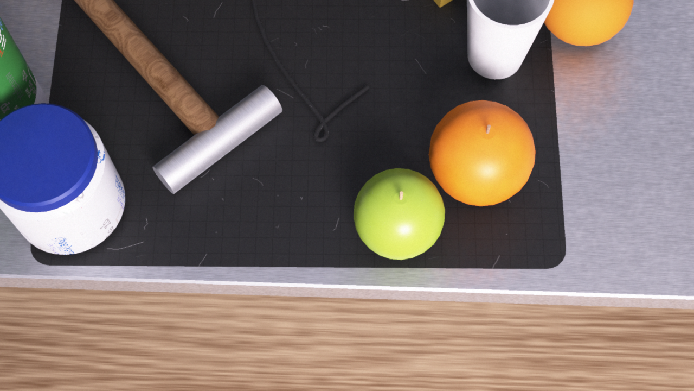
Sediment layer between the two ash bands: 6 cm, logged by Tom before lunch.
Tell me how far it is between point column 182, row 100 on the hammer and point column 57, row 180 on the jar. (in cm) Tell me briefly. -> I get 14.3 cm.
